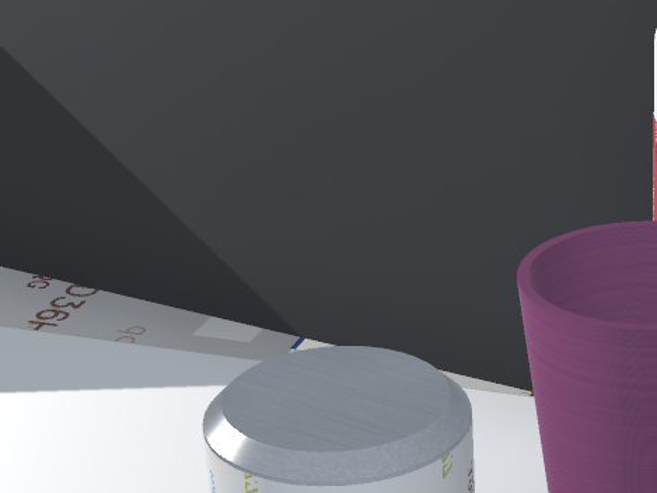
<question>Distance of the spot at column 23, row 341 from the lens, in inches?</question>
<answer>29.2 inches</answer>
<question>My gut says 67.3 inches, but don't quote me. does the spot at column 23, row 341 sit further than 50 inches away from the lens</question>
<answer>no</answer>
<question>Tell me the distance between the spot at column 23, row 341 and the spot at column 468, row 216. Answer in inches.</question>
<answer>7.1 inches</answer>
